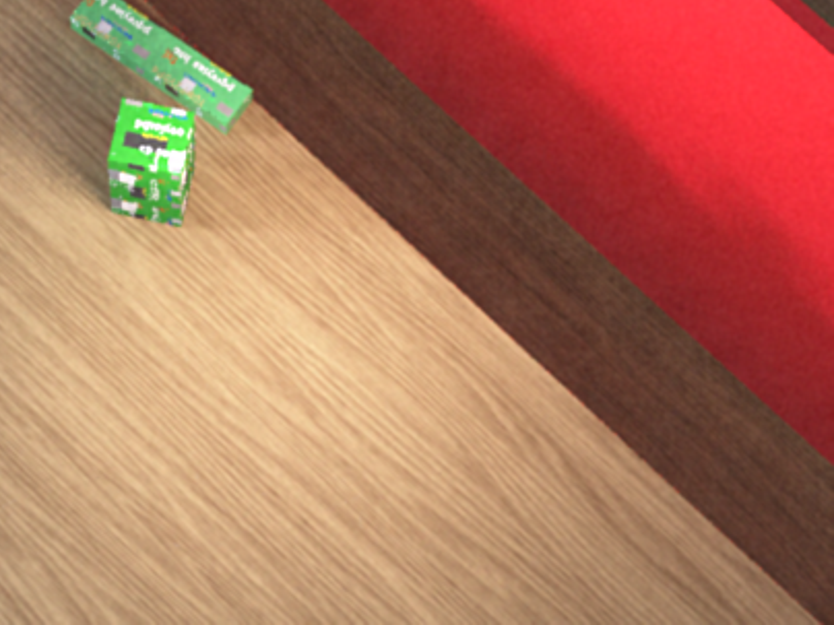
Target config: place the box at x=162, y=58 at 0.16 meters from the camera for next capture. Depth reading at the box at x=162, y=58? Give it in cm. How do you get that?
Physical size ≈ 5.3 cm
Opposite edges: (146, 80), (175, 37)
Size in pixels = √((175 - 146)² + (80 - 37)²) = 52 px
Focal length ≈ 3720 px
Distance from the camera = focal length × physical size / size in pixels = 3720 × 5.3 / 52 = 379.2 cm
